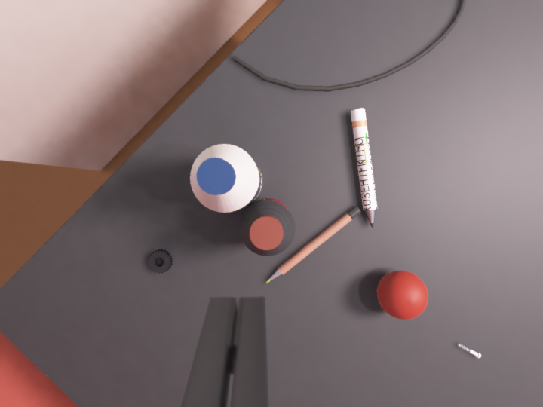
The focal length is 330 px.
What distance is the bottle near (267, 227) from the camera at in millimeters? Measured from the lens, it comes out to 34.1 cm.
341 mm
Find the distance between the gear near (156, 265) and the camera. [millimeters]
483 mm
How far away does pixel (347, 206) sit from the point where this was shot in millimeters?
488 mm
